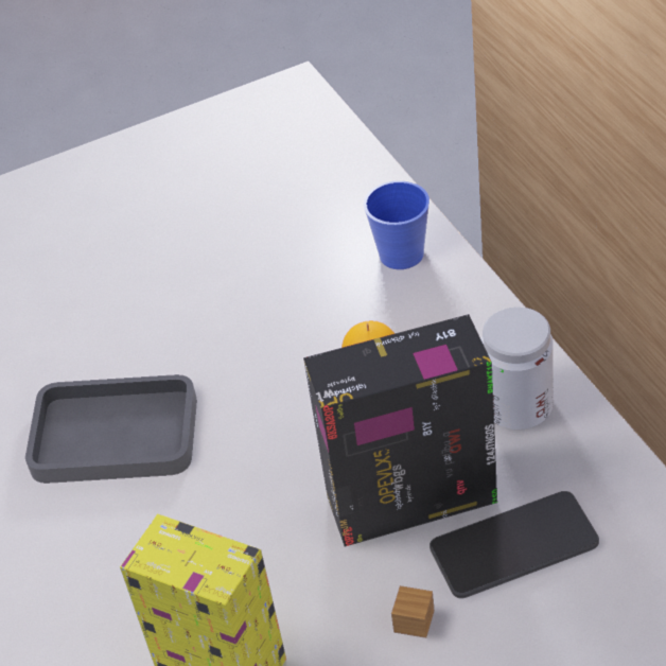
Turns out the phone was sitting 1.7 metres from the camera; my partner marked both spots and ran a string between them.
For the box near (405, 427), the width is 0.19 metres.
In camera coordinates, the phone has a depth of 1.7 metres.
